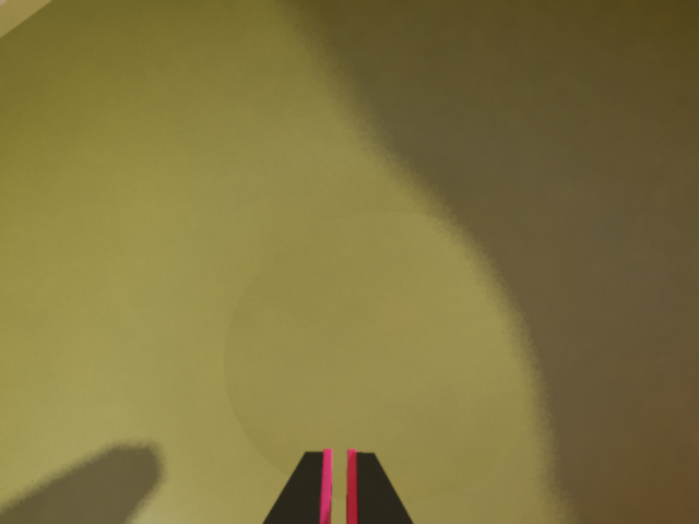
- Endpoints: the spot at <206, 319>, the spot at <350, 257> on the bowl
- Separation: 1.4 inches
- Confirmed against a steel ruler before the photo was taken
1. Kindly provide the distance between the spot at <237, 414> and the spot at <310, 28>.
3.6 inches
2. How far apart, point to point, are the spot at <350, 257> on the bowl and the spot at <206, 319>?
According to the information above, 1.4 inches.
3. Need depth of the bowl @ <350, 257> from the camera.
The depth is 5.8 inches.
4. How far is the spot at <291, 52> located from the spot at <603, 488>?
Straight line: 4.9 inches.
